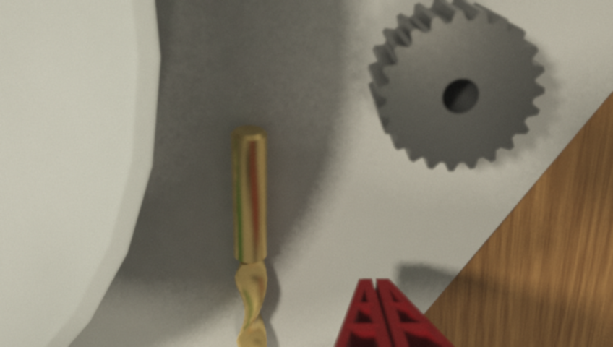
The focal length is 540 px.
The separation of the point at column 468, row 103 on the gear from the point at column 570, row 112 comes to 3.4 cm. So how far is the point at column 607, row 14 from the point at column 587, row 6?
Roughly 0.5 cm.
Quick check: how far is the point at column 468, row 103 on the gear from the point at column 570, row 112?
3.4 cm.
